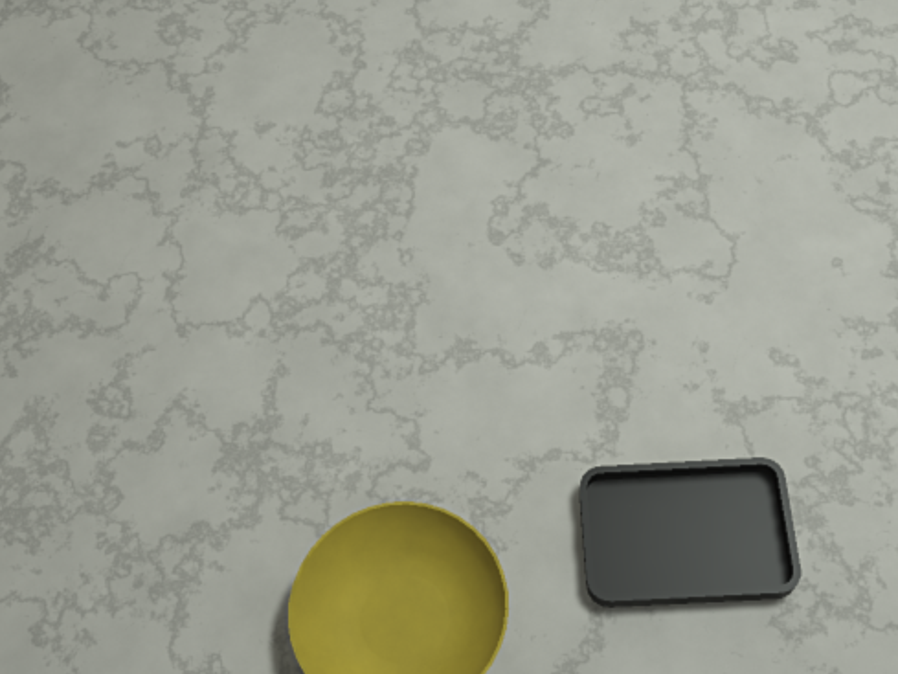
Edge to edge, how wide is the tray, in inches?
5

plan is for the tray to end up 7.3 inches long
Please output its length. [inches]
7.2

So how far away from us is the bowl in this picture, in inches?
36.7

